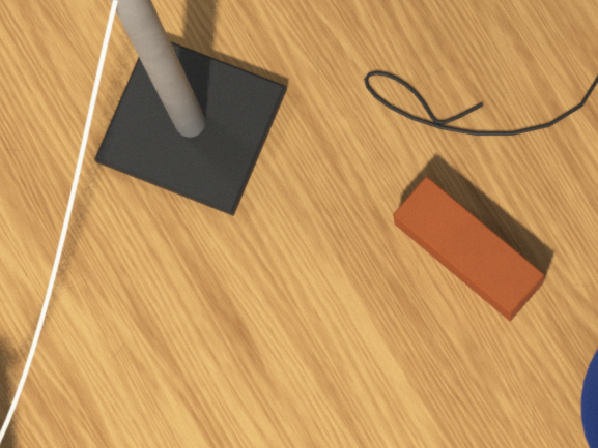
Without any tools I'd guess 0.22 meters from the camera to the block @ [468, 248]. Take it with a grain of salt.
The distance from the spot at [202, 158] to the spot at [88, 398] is 0.2 meters.
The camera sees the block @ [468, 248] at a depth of 1.91 meters.
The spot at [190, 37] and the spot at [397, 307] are 0.26 meters apart.
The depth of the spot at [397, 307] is 1.95 meters.
